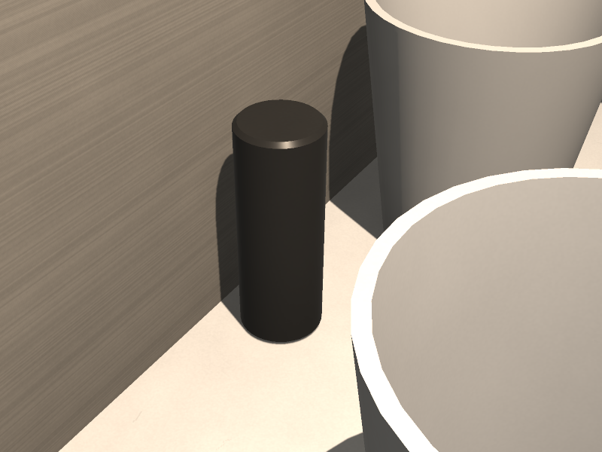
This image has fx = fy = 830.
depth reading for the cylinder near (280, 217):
22.2cm.
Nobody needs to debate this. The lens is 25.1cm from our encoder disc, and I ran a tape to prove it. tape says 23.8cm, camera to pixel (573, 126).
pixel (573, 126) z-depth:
23.8cm.
